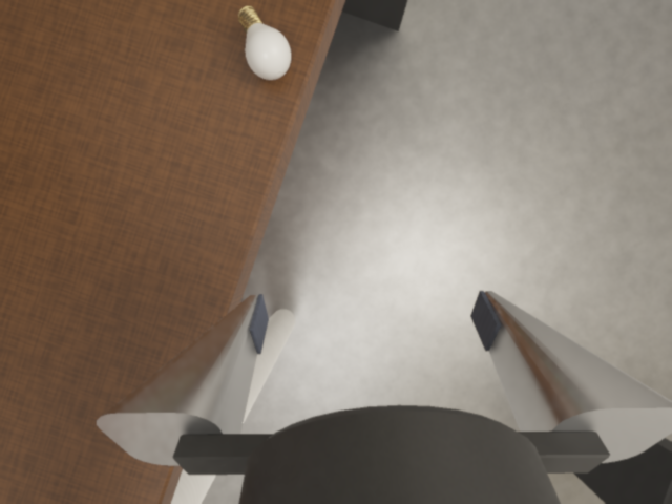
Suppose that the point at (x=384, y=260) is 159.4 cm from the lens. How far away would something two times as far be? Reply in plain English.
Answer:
Going by the figure you gave, it's 318.8 cm.
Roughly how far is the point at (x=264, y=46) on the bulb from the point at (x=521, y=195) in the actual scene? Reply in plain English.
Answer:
Measured point to point, the point at (x=264, y=46) on the bulb and the point at (x=521, y=195) are 168.4 cm apart.
